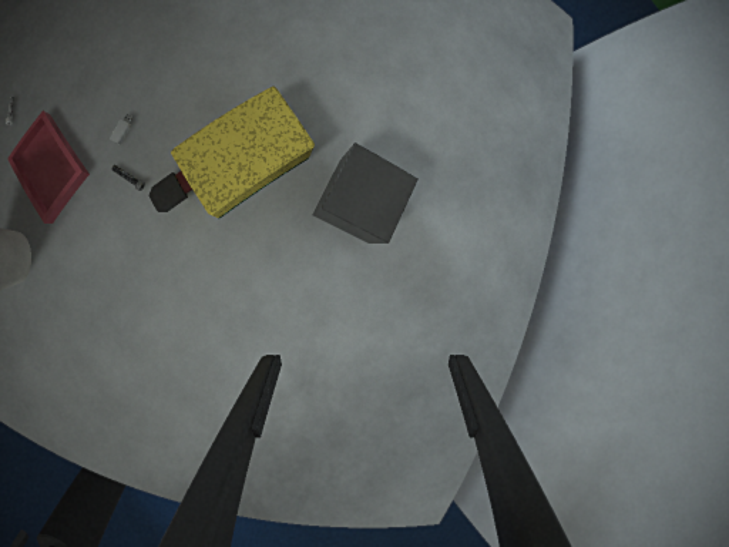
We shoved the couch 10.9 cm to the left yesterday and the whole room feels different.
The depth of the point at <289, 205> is 26.7 cm.
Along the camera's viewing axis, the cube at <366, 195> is 22.8 cm out.
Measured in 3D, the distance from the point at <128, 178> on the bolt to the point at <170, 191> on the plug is 4.5 cm.
